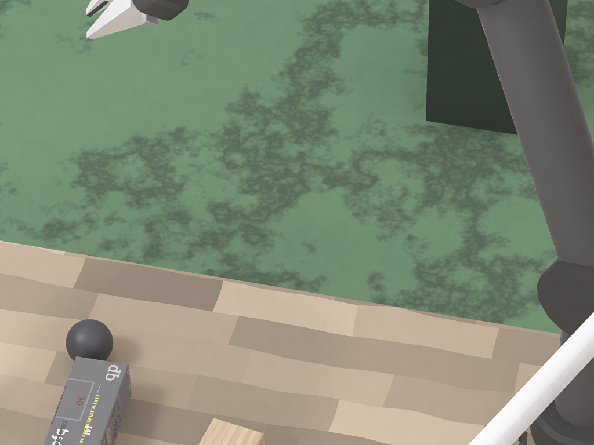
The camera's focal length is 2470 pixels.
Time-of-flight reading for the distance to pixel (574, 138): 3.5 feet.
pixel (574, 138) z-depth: 3.5 feet
